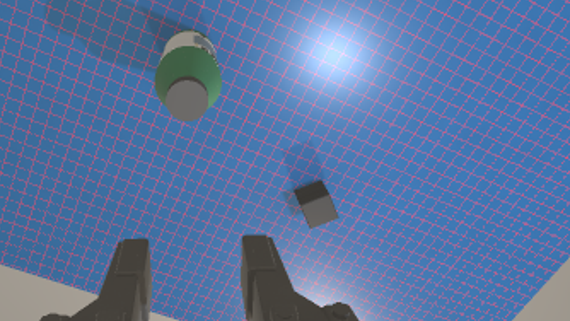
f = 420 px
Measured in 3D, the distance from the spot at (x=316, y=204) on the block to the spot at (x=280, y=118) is 0.1 m.
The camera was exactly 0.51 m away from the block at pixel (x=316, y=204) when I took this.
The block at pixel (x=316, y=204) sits 0.51 m from the camera.
